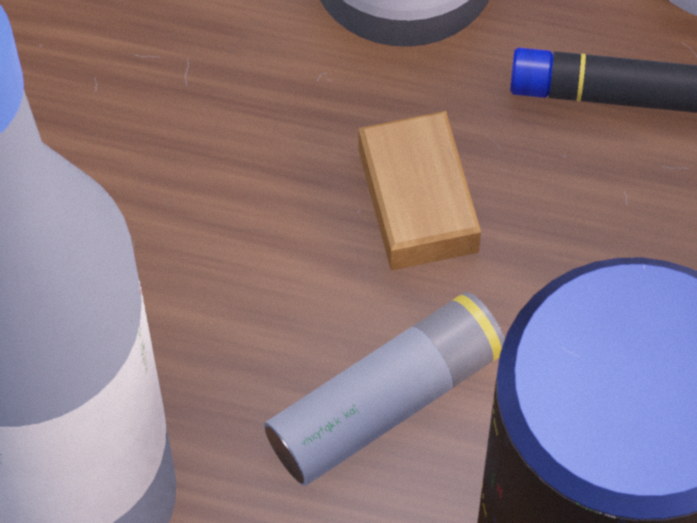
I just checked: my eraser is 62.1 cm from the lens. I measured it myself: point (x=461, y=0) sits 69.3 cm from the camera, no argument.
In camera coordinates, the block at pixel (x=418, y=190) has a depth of 66.5 cm.
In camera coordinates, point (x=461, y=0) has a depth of 69.3 cm.
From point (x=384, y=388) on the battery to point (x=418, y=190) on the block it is 6.6 cm.
